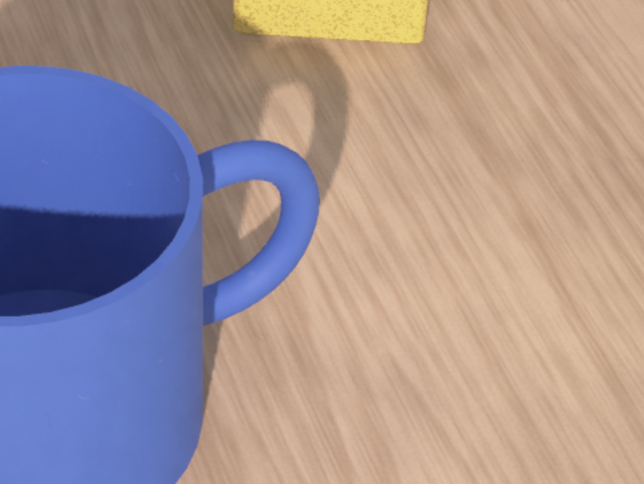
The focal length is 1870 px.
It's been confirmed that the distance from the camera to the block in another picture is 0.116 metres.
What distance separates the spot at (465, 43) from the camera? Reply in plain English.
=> About 0.601 metres.
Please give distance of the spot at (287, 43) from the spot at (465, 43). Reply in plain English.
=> 0.057 metres or so.
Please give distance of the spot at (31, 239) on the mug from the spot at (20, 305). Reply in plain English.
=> Approximately 0.021 metres.
